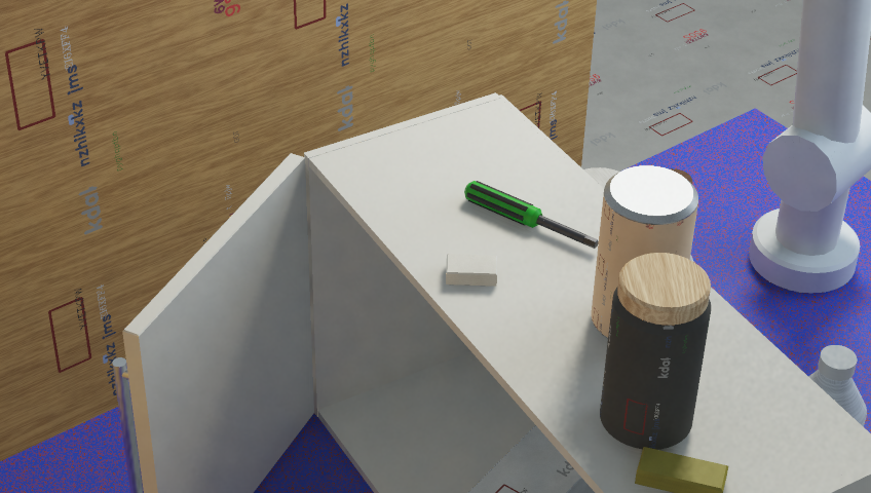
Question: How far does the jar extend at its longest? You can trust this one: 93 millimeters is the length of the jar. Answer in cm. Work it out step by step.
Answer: True size ≈ 9.3 cm (your figure)
No estimate is needed, so the answer is 9.3 cm.
